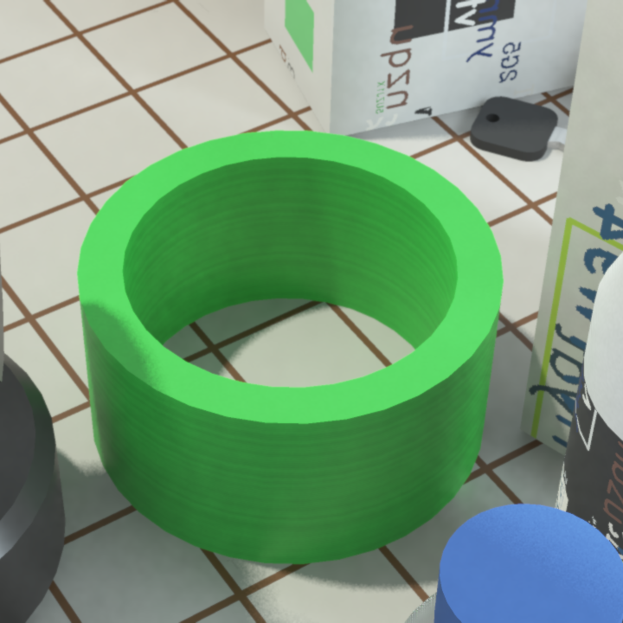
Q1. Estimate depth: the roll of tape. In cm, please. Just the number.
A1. 36.8

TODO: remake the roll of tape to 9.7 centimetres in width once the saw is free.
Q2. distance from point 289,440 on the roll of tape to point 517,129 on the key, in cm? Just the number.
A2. 17.1

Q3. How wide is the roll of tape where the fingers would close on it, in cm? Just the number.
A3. 9.2

